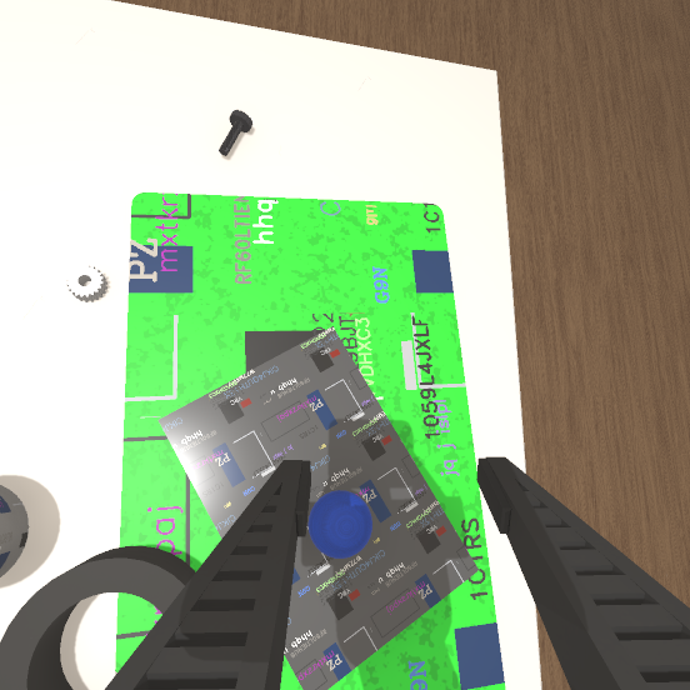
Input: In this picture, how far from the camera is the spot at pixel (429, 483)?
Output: 375 mm
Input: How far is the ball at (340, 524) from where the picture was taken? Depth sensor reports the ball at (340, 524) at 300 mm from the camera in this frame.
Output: 300 mm
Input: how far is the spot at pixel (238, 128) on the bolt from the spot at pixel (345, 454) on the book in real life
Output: 280 mm
